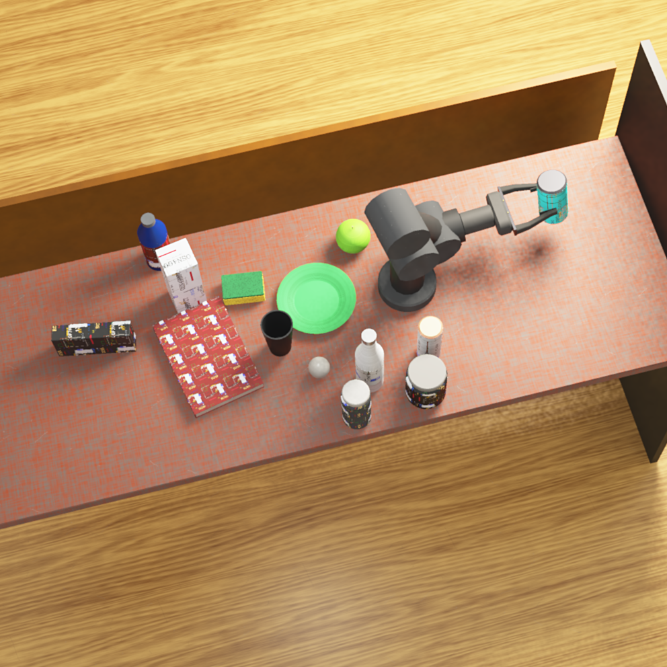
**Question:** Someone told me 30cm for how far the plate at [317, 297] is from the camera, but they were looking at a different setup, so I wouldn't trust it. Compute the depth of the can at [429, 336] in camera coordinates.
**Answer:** roughly 292cm

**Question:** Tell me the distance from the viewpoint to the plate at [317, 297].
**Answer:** roughly 312cm

